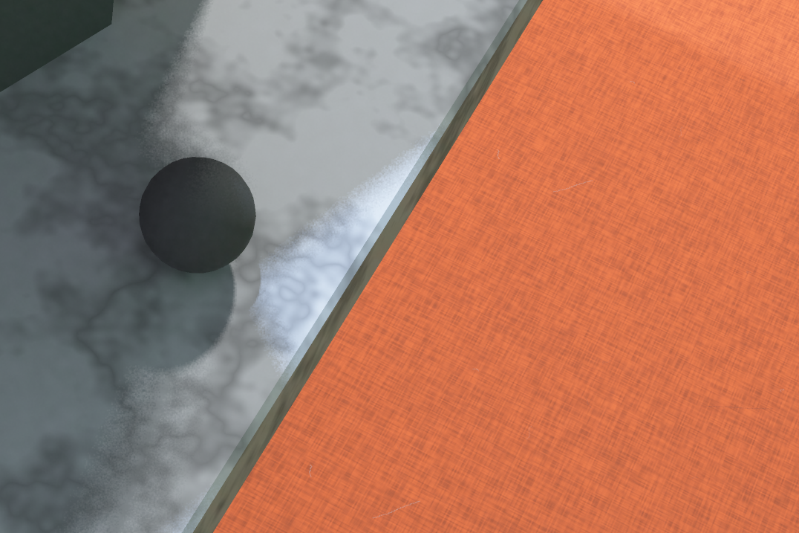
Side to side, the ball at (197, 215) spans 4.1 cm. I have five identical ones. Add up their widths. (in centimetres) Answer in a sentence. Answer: Going by the figure you gave, it's 20.5 cm.
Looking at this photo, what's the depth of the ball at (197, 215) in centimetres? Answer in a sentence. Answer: It's 64.6 cm away.
